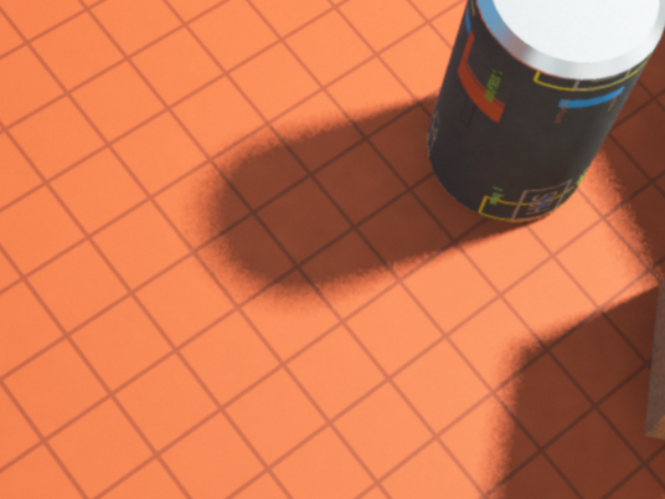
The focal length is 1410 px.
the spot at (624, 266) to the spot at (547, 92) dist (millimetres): 121
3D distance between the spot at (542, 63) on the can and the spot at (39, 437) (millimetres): 222
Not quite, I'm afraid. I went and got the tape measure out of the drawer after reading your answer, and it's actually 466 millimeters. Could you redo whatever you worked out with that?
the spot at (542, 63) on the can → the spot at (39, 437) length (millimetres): 466
